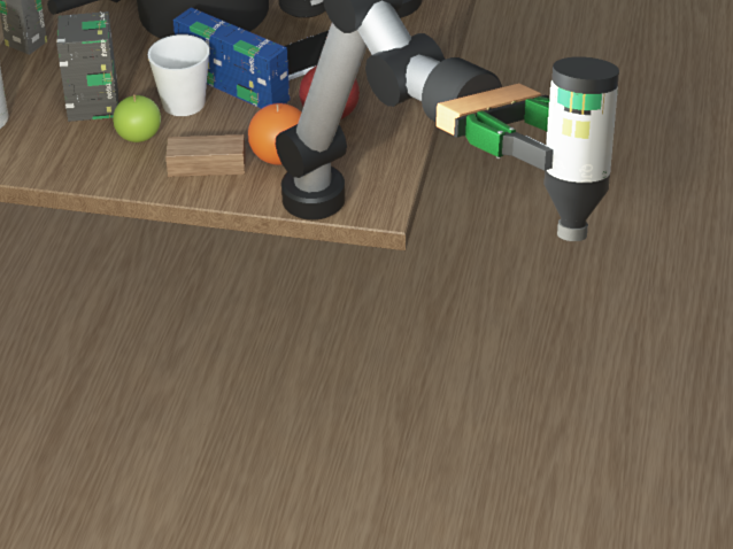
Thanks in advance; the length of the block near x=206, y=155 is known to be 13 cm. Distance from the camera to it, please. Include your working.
Real size = 13.0 cm (as stated)
Opposite edges: (165, 157), (245, 154)
Size in pixels = √((245 − 165)² + (157 − 154)²) = 80 px
Focal length ≈ 1880 px
Depth = focal length × real size ÷ size in pixels = 1880 × 13.0 ÷ 80 = 305.5 cm
